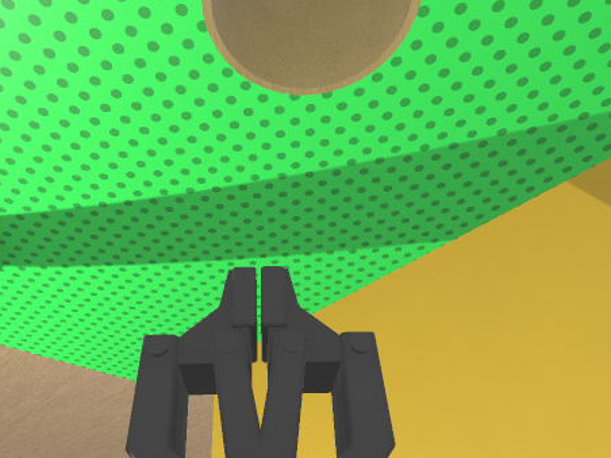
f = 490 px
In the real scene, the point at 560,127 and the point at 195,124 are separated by 252mm, point to point.
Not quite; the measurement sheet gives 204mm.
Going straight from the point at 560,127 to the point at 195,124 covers 204mm.
